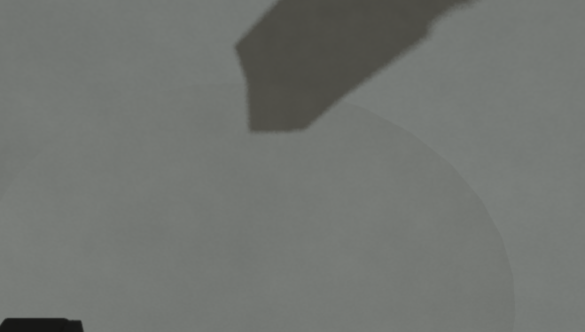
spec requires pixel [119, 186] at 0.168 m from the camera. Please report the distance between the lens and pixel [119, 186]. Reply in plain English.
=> The depth of pixel [119, 186] is 0.126 m.
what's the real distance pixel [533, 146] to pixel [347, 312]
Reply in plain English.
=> Going straight from pixel [533, 146] to pixel [347, 312] covers 0.058 m.
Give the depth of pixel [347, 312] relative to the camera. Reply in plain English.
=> Pixel [347, 312] has a depth from the camera of 0.14 m.
